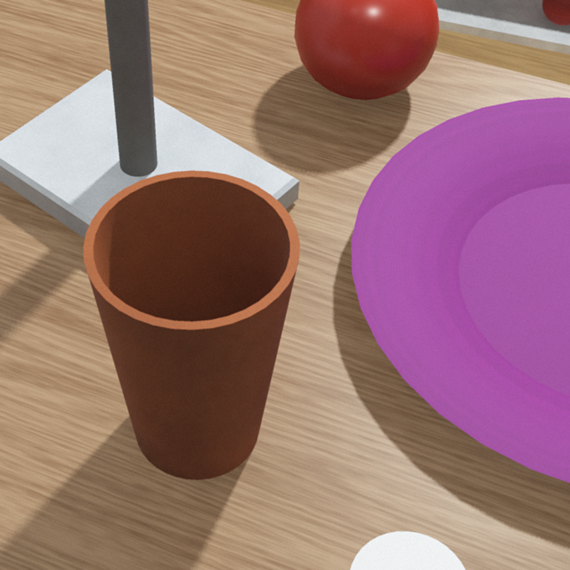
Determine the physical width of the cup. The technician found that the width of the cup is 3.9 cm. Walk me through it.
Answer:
Real span = 3.9 cm (given)
Answer: 3.9 cm
